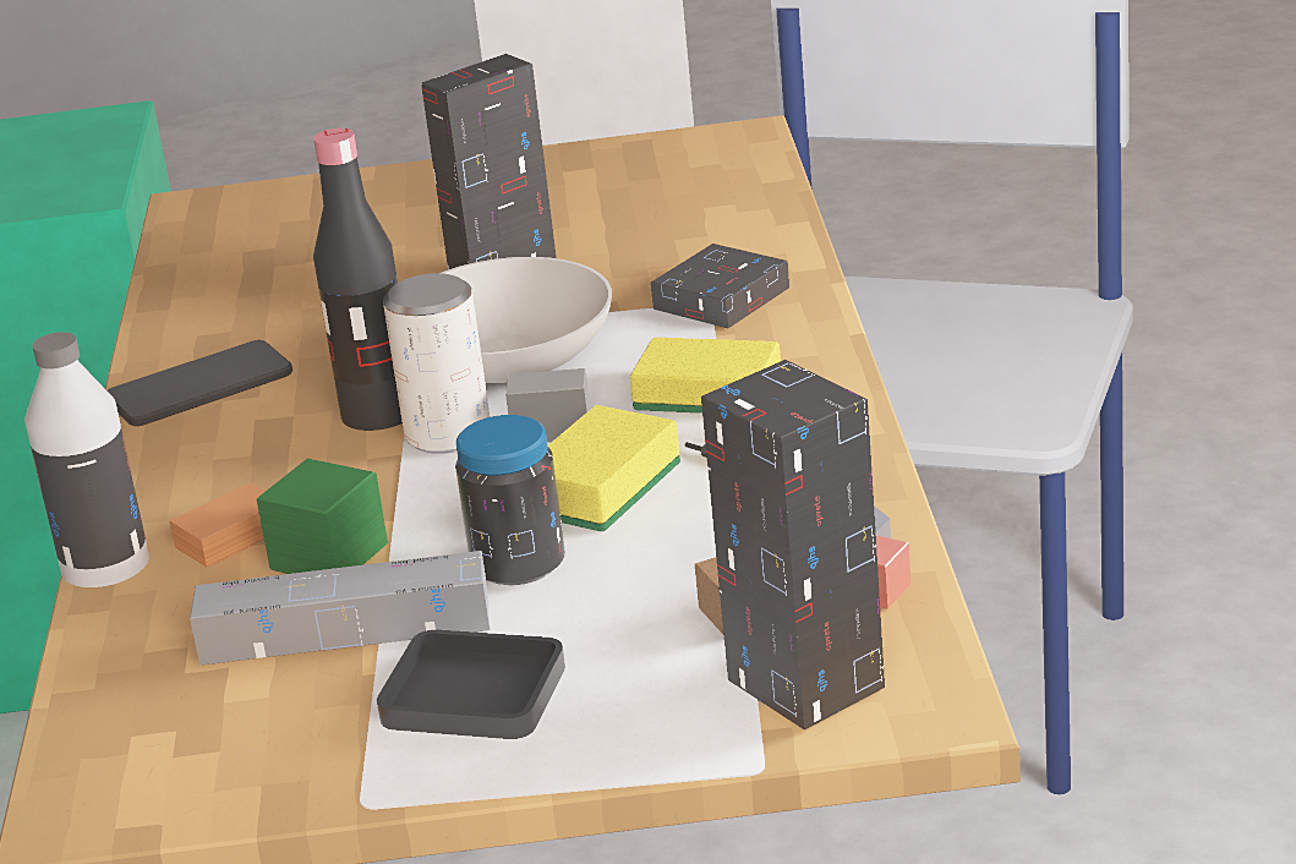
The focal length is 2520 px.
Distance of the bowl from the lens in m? 2.1
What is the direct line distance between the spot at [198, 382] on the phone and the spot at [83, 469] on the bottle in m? 0.3
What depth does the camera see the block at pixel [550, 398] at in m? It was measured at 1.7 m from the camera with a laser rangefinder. 1.7
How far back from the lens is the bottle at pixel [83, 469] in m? 1.6
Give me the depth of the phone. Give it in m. 1.8
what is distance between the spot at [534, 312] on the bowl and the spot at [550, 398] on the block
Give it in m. 0.2
